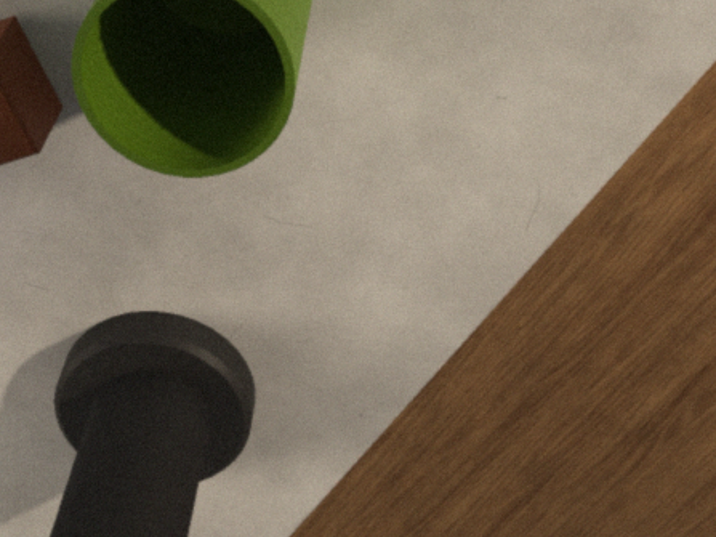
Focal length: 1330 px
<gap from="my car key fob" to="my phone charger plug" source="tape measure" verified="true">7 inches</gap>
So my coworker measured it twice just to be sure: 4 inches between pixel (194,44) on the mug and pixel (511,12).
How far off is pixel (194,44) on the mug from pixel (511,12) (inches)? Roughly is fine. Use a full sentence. Taking depth into account, pixel (194,44) on the mug and pixel (511,12) are 4 inches apart.
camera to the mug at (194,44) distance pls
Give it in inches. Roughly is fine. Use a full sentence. The distance from the camera to the mug at (194,44) is 16 inches.
